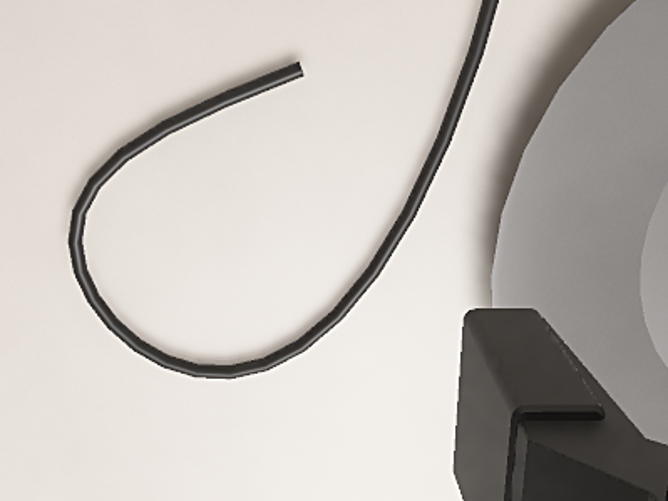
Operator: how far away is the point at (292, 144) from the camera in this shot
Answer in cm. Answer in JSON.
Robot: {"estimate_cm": 31.8}
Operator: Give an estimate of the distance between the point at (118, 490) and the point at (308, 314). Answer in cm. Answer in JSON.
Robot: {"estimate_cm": 9.8}
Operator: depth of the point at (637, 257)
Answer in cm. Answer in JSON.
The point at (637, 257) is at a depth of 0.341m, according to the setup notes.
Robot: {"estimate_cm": 34.1}
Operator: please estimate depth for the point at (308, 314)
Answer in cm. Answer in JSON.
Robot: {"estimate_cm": 34.3}
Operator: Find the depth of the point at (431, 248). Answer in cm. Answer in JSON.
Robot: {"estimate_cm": 33.8}
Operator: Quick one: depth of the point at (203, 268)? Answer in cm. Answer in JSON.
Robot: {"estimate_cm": 33.2}
